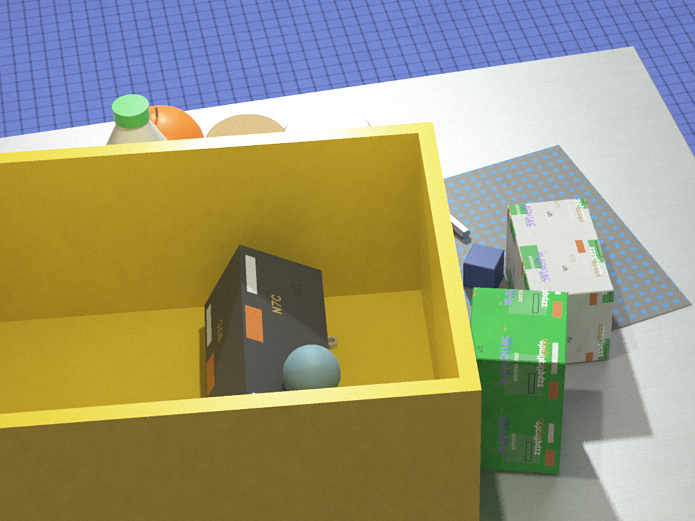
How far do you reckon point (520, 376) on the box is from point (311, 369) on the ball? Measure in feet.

0.5 feet.

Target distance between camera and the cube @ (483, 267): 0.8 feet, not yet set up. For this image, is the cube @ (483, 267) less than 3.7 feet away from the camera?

No.

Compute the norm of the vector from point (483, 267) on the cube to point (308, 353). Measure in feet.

0.8 feet.

